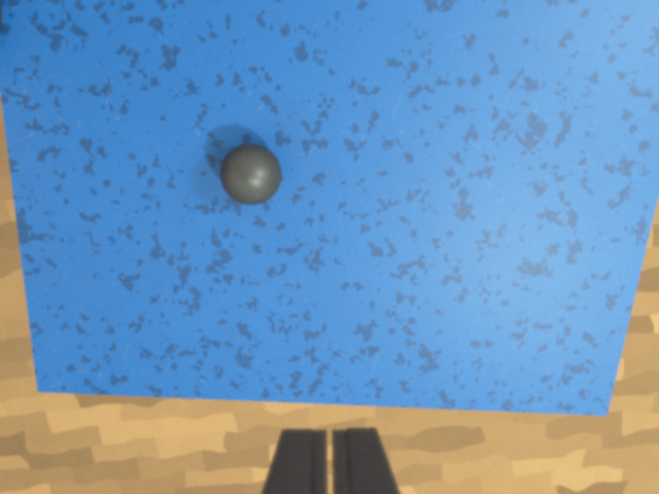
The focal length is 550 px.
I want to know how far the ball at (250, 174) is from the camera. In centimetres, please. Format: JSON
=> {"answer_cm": 36.1}
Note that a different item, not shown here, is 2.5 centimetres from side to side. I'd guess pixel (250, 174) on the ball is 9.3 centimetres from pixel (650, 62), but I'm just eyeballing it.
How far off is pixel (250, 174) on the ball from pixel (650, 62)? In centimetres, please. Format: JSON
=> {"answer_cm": 28.7}
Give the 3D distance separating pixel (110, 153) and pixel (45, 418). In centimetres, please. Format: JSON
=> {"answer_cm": 23.7}
